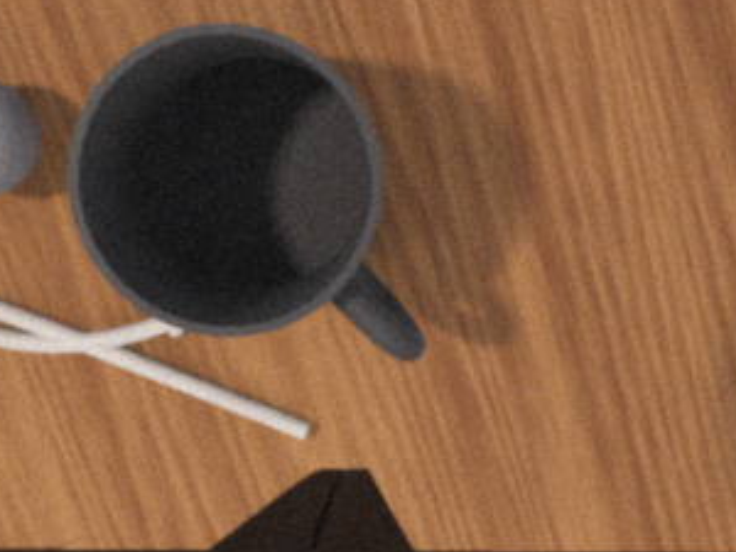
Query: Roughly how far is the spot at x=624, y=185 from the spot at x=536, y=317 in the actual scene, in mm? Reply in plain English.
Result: Straight-line distance, the spot at x=624, y=185 to the spot at x=536, y=317: 59 millimetres.
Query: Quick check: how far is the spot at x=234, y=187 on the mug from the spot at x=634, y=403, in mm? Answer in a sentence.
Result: The vector from the spot at x=234, y=187 on the mug to the spot at x=634, y=403 has a length of 170 millimetres.
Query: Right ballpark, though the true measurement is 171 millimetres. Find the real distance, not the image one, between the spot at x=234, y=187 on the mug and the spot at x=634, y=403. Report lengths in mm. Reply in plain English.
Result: Straight-line distance, the spot at x=234, y=187 on the mug to the spot at x=634, y=403: 171 millimetres.
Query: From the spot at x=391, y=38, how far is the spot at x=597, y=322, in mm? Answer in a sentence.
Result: The direct distance between the spot at x=391, y=38 and the spot at x=597, y=322 works out to 130 millimetres.
